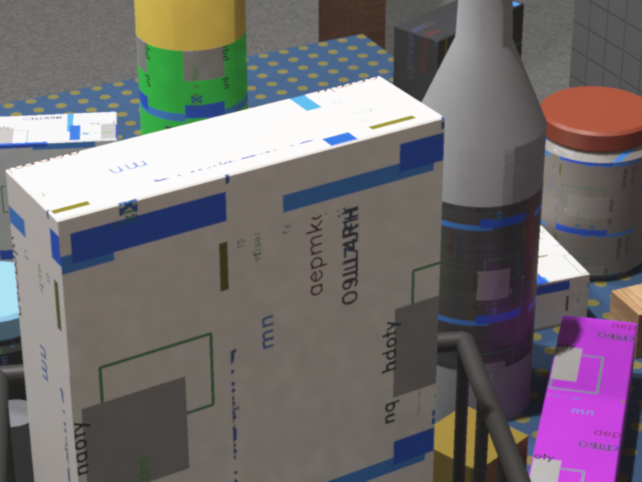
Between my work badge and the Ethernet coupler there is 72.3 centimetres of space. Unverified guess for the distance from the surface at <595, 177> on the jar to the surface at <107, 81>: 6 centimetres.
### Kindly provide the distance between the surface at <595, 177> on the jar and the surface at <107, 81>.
222.8 centimetres

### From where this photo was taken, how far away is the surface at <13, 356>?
98.9 centimetres

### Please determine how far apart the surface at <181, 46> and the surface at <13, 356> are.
33.3 centimetres

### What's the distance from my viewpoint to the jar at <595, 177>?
124 centimetres

